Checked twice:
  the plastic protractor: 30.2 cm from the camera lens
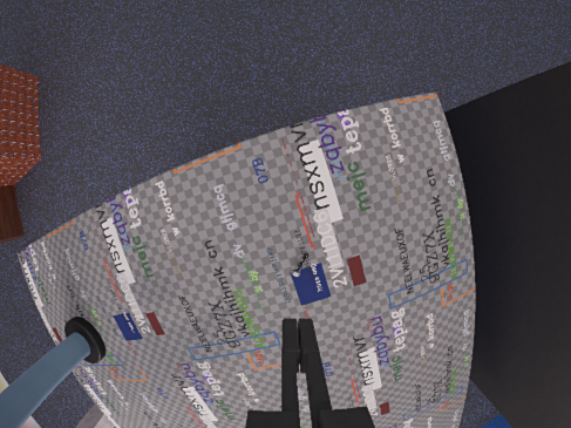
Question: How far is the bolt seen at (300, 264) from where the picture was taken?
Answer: about 27.8 cm

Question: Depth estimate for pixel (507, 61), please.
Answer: about 87.3 cm

